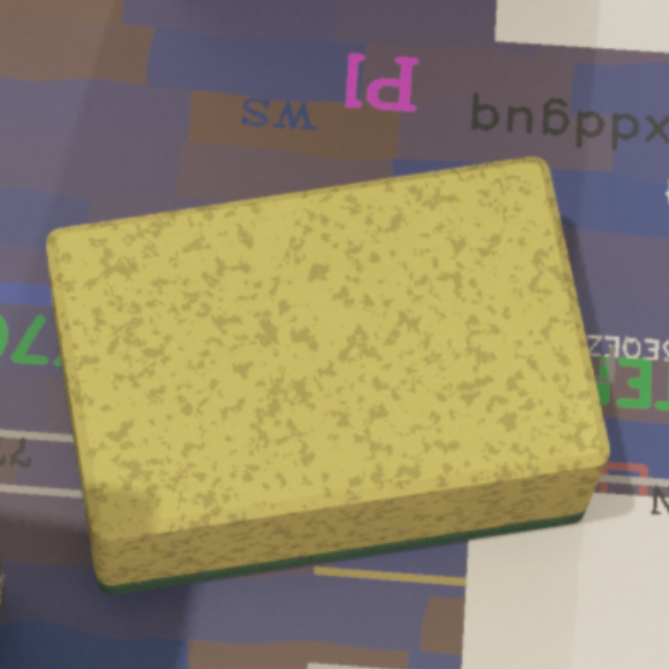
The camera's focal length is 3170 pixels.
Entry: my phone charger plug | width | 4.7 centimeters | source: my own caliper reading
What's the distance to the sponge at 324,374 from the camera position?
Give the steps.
Real span ~ 9.9 cm
Endpoints: (70, 414), (584, 335)
Apparent span = sqrt((584 - 70)**2 + (414 - 335)**2) = 520 px
Distance from the camera = focal length * real span / apparent span = 3170 * 9.9 / 520 = 60.4 cm
